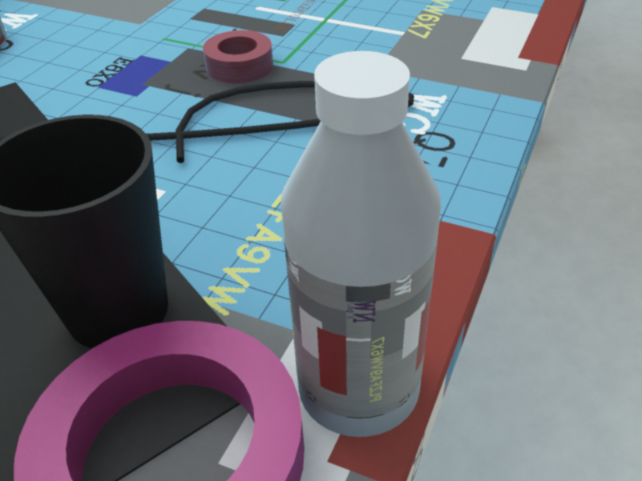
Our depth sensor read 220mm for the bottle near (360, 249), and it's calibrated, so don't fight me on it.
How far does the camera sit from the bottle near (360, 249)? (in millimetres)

220mm.

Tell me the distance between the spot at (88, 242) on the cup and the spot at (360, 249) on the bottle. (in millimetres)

123mm.

